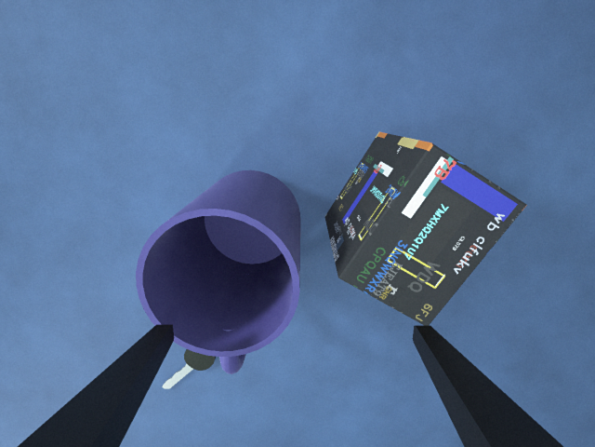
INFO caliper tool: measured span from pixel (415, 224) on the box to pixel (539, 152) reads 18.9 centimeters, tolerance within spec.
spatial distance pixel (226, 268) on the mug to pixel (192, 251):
3.8 centimeters
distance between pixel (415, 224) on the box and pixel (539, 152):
18.9 centimeters
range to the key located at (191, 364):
35.5 centimeters
